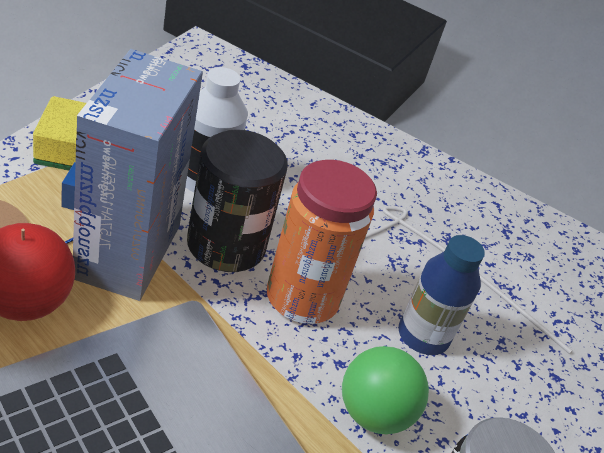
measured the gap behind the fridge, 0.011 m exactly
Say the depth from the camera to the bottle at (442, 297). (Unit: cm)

66.7

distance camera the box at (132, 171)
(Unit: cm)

59.6

